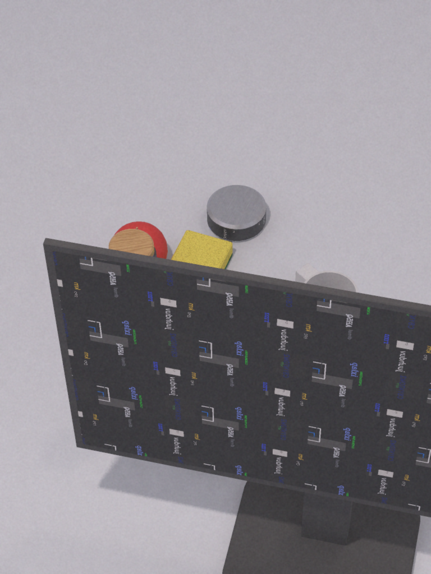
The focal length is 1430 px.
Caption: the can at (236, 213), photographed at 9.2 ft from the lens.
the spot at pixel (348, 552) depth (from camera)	7.8 ft
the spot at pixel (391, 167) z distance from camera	9.7 ft
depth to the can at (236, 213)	9.2 ft
